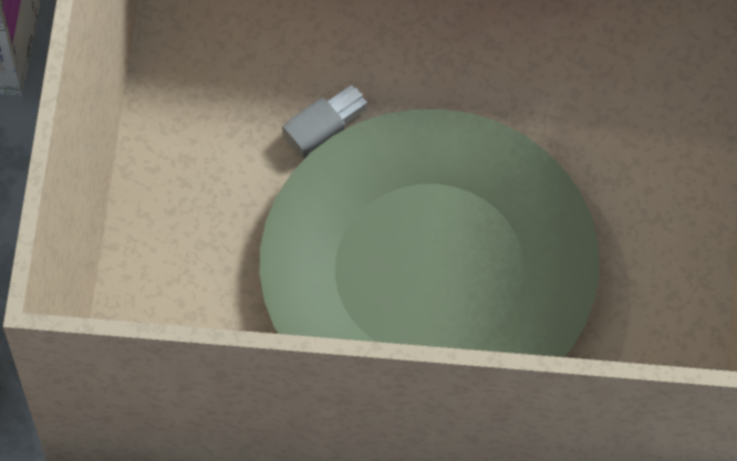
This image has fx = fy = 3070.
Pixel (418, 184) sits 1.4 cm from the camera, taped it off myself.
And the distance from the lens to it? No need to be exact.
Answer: I think there's been a mix-up: it looks like 1.4 m, not 1.4 cm.
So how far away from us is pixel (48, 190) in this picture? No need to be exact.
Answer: It's 1.2 m away.
